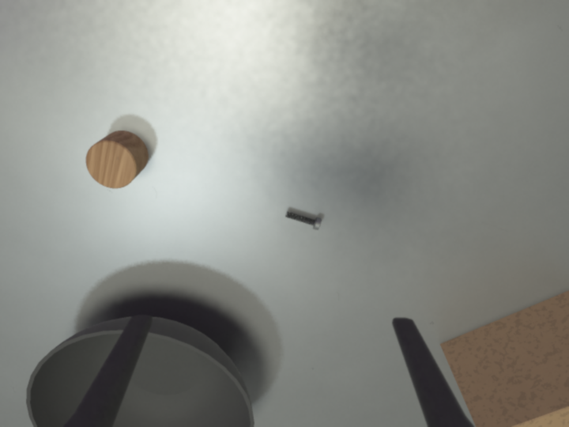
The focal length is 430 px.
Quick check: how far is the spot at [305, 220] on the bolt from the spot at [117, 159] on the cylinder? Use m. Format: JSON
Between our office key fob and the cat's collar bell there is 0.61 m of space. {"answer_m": 0.137}
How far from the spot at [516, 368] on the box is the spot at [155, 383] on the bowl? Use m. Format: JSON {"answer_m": 0.303}
